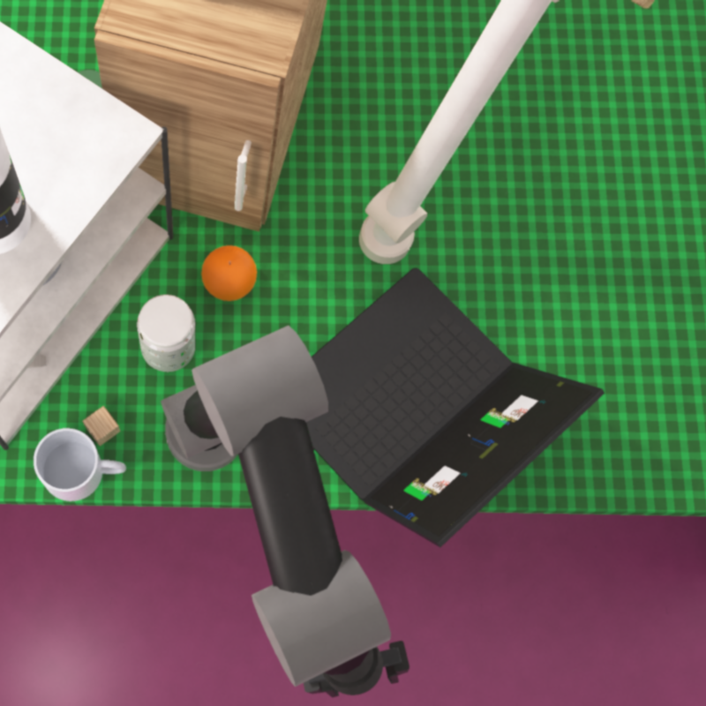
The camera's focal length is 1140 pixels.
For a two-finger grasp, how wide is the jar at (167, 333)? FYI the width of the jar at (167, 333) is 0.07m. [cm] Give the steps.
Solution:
Physical size ~ 7.0 cm (as stated)
No estimate is needed, so the answer is 7.0 cm.
